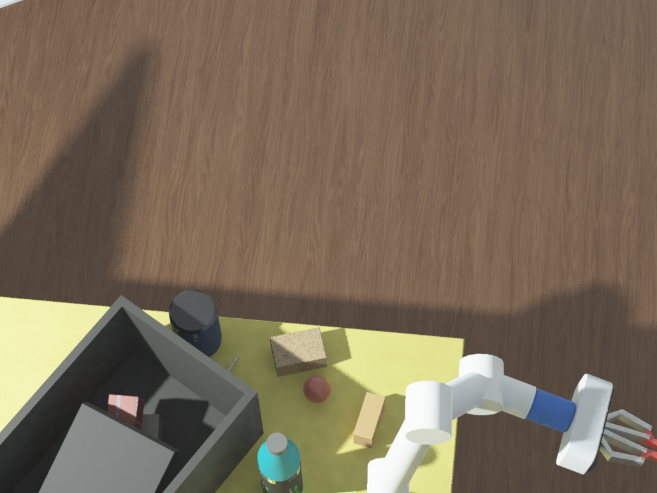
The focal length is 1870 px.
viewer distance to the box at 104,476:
2.73 m.
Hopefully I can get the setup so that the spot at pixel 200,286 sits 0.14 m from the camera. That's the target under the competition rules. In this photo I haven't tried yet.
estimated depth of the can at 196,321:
2.85 m.
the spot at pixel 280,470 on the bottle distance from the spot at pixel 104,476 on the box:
0.26 m.
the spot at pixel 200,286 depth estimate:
3.75 m.
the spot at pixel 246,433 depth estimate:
2.8 m.
